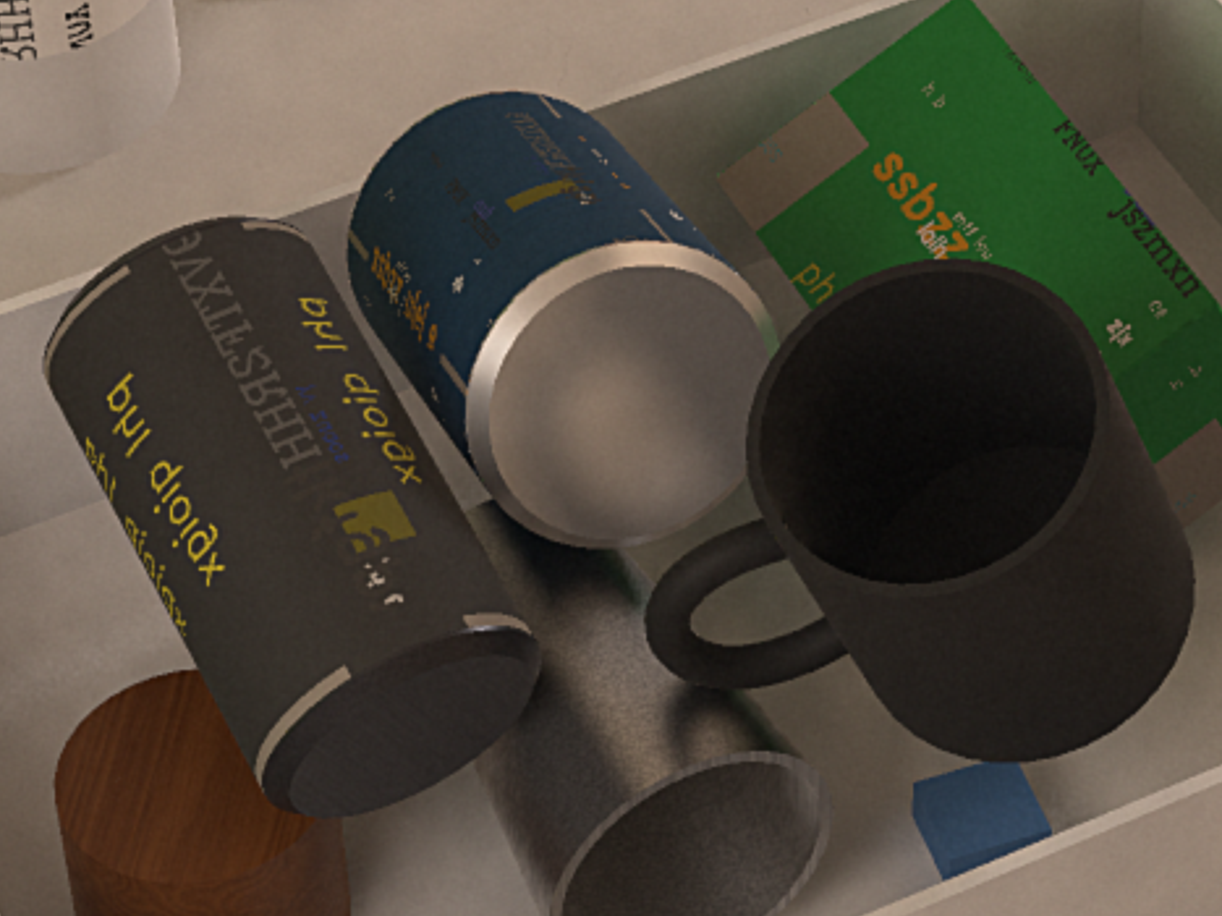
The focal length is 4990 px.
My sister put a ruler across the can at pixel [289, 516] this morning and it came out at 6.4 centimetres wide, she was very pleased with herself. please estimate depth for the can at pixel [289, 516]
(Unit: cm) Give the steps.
True size = 6.4 cm (as stated)
Edges: (156, 584), (422, 443)
Size in the image = sqrt((422 - 156)^2 + (584 - 443)^2) = 301 px
Distance = focal length * true size / size in the image = 4990 * 6.4 / 301 = 106.1 cm
